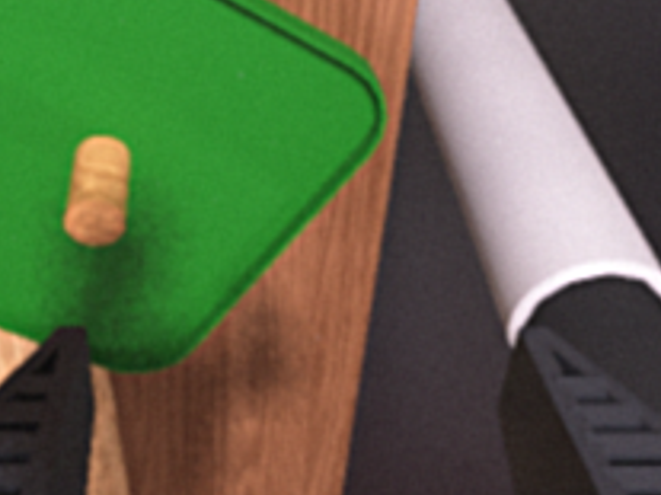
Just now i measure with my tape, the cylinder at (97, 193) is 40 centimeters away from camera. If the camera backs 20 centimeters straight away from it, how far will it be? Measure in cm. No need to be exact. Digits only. 60
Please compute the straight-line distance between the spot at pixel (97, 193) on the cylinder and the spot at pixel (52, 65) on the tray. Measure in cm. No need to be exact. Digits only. 6
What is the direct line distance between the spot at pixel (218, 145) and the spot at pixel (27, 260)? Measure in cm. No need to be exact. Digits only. 13
